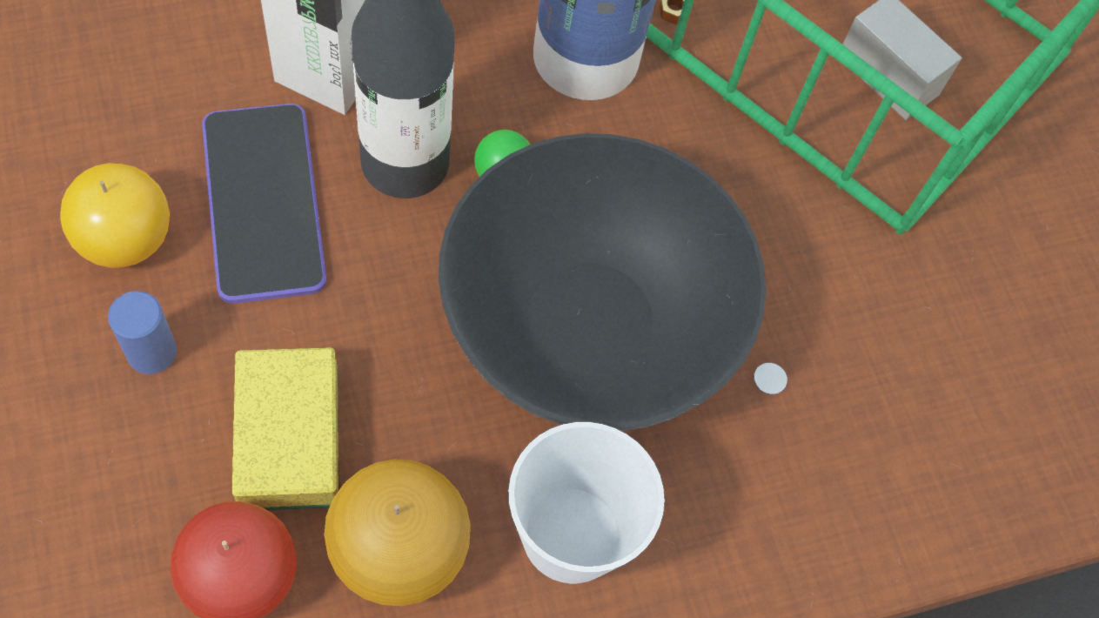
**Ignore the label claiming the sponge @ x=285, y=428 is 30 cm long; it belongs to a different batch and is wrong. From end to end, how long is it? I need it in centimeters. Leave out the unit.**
9.6

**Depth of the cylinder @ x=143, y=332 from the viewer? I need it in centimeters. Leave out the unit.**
77.7

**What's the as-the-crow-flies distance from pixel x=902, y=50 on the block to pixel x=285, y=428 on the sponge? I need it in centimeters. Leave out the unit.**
48.9

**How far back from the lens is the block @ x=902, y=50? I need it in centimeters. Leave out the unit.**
91.5

